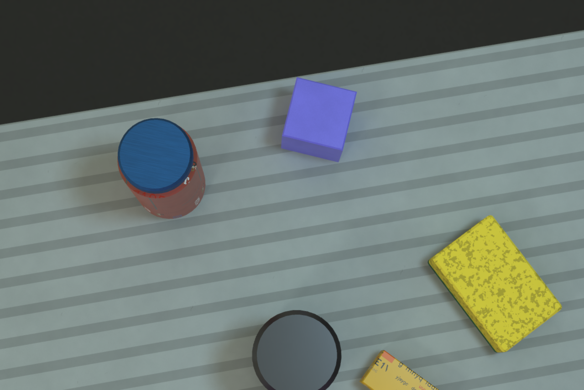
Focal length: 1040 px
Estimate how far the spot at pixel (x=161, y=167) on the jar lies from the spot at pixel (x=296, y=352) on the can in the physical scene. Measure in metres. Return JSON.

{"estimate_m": 0.187}

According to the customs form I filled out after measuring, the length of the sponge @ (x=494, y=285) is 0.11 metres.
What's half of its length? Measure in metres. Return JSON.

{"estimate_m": 0.055}

